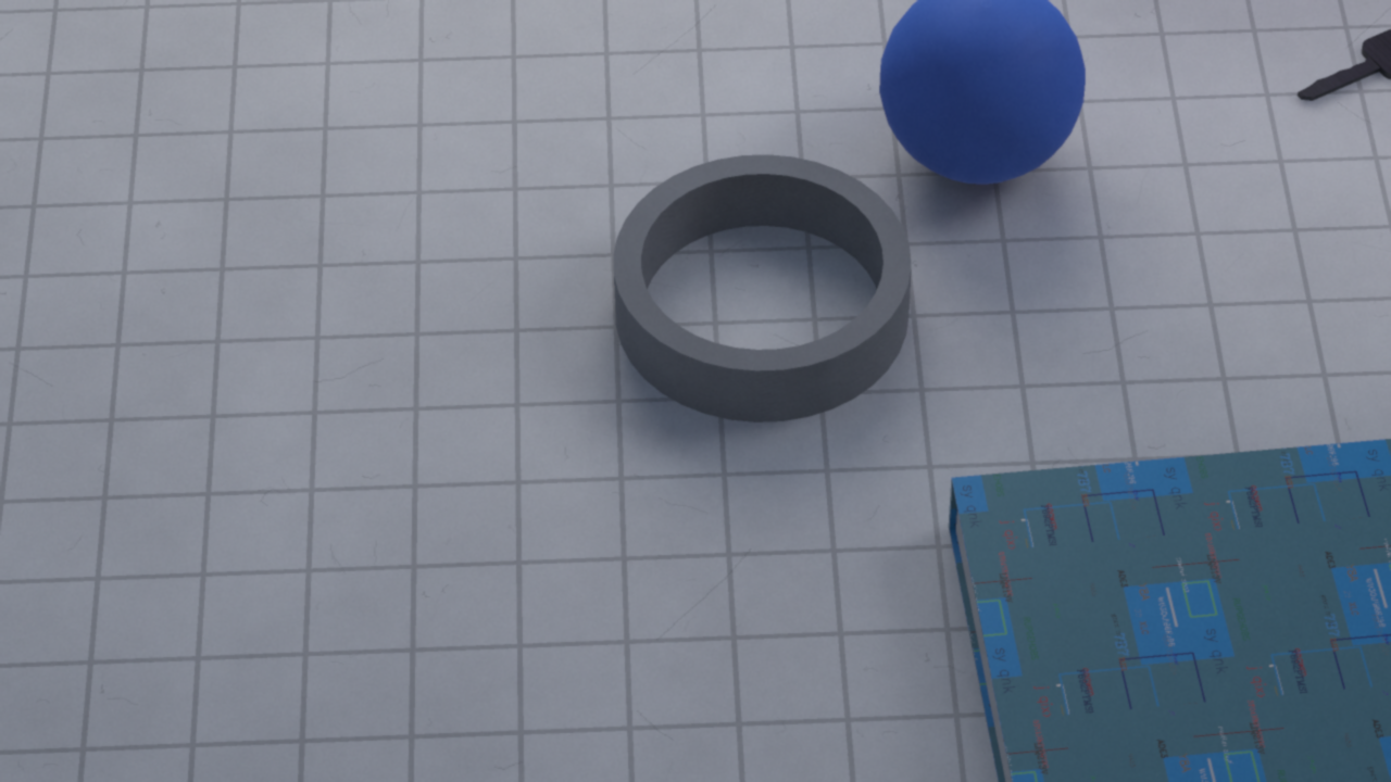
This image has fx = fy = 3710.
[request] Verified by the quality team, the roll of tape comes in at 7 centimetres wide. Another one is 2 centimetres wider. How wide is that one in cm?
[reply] Going by the figure you gave, it's 9 centimetres.
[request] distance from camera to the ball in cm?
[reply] The camera sees the ball at a depth of 89 centimetres.
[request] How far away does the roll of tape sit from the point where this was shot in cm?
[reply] The roll of tape is at a depth of 86 centimetres.
